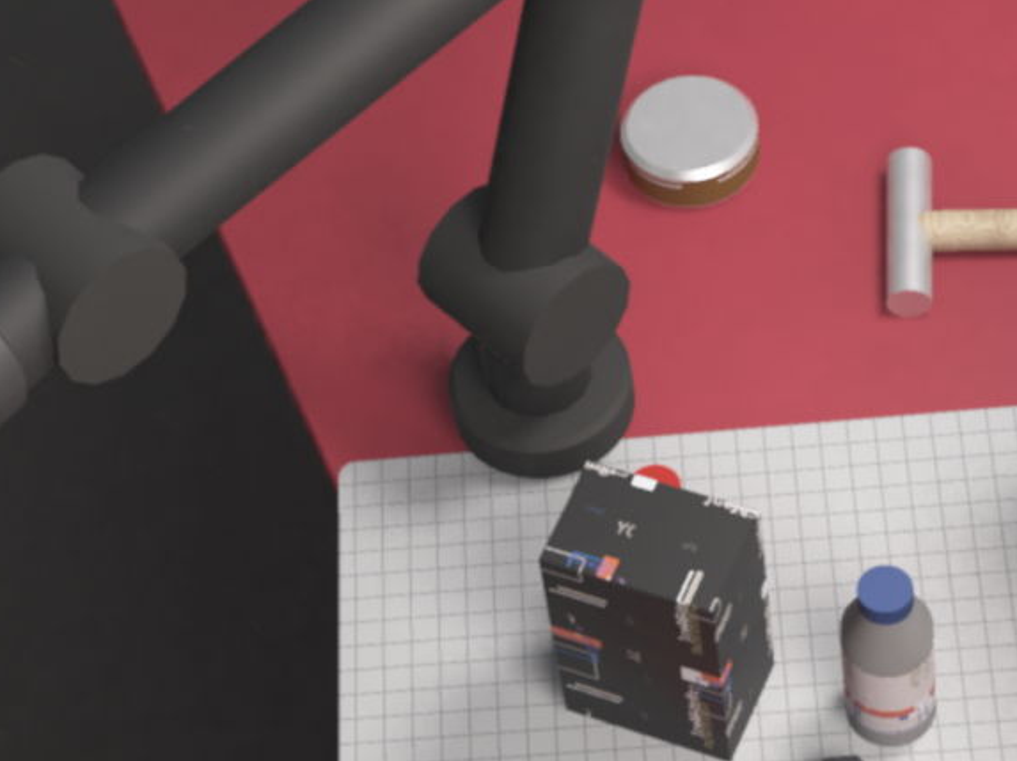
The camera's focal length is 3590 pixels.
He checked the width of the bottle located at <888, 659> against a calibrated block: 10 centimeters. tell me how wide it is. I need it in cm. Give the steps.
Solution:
Actual size = 10.0 cm (given)
Answer: 10.0 cm
